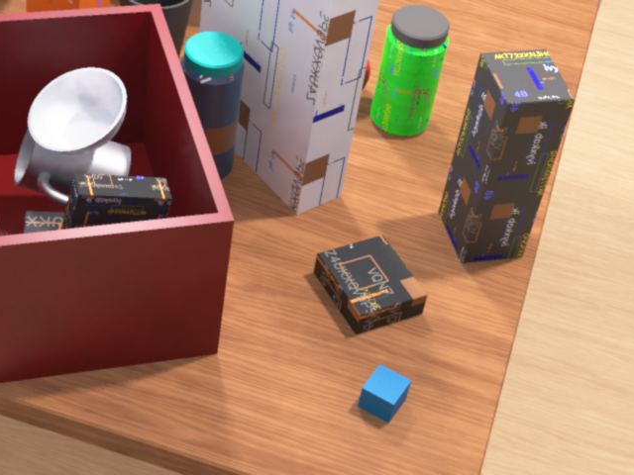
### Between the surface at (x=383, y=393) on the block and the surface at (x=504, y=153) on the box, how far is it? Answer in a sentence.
Measured in 3D, the distance from the surface at (x=504, y=153) on the box to the surface at (x=383, y=393) on the block is 251 millimetres.

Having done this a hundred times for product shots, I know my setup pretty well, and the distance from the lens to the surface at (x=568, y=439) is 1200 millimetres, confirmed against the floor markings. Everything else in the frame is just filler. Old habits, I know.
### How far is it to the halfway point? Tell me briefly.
That would be 600 millimetres.

